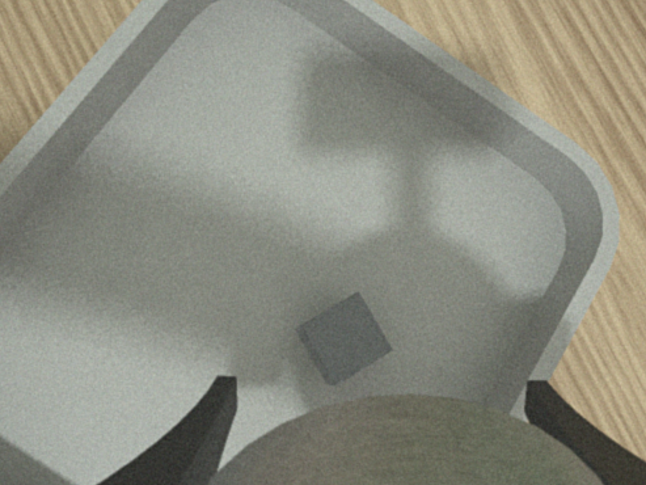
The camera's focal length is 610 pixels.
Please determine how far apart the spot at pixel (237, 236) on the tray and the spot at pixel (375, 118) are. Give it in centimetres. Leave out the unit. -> 7.1
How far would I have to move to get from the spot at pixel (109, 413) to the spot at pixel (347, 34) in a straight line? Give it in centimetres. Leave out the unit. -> 16.1
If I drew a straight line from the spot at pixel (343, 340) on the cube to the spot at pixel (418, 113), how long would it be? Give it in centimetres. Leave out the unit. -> 9.8
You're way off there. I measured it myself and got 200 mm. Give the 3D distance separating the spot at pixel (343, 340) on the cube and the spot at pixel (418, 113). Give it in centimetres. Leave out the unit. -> 20
